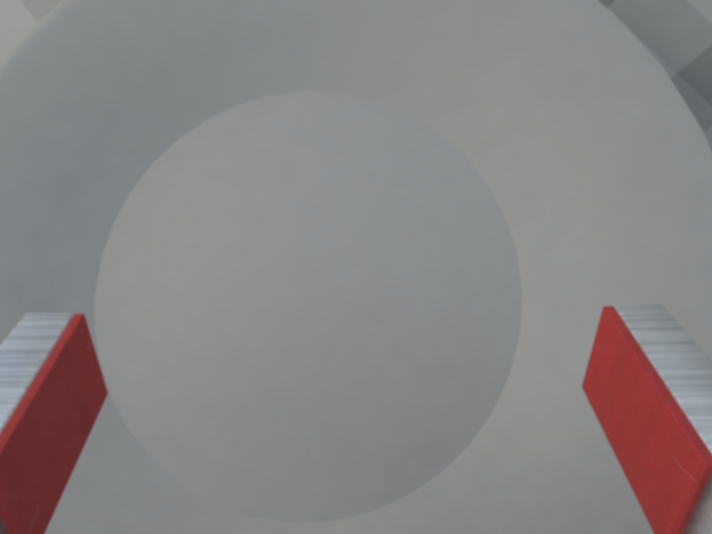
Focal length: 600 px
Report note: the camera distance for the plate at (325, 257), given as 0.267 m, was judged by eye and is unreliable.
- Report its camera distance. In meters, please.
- ~0.159 m
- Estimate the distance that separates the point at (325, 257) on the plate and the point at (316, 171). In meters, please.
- ~0.024 m
